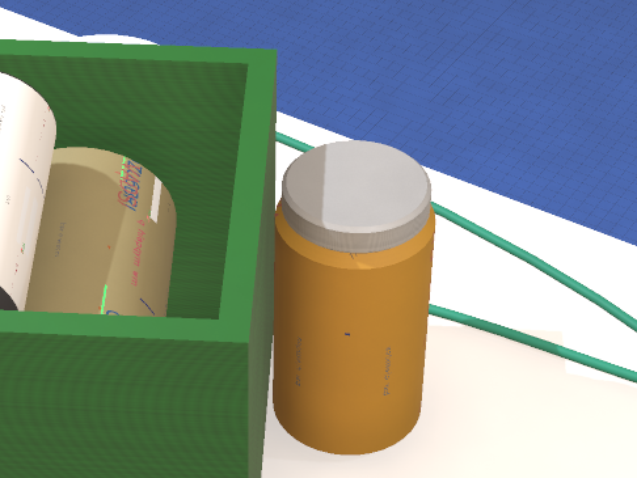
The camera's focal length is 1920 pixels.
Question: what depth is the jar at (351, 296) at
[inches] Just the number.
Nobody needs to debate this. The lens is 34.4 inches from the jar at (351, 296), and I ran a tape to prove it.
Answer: 34.4

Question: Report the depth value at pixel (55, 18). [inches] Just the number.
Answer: 104.8

